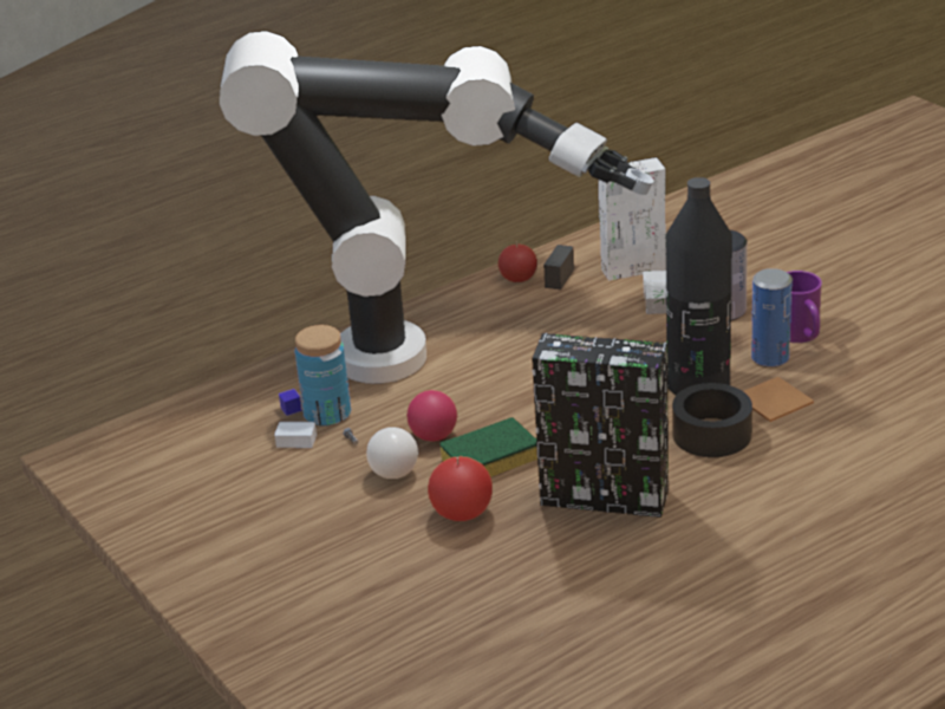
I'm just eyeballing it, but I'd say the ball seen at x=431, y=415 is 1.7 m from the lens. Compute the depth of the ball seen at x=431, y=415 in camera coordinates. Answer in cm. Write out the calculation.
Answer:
Real span ≈ 6.6 cm
Edge pixels: (406, 415), (456, 415)
Span in the image = 456 − 406 = 50 px
Focal length ≈ 1790 px
Distance = focal length × real span / span in the image = 1790 × 6.6 / 50 = 236.3 cm
